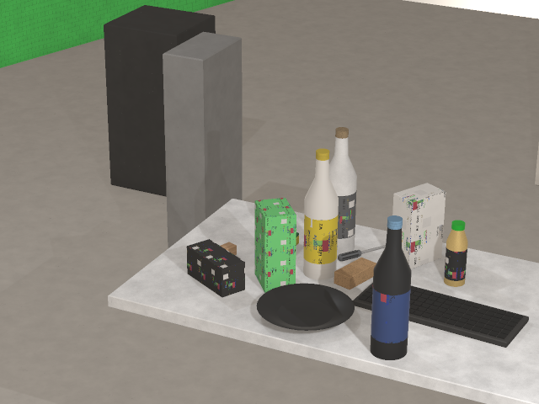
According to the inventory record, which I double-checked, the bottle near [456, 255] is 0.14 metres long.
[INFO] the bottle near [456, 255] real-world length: 0.14 metres
